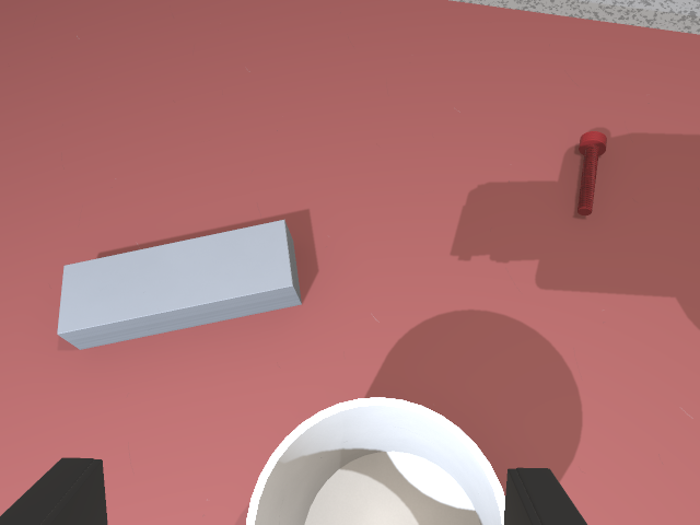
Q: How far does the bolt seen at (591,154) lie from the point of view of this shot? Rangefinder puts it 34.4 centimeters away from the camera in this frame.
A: 34.4 centimeters.
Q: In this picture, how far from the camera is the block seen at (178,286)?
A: Roughly 32.1 centimeters.
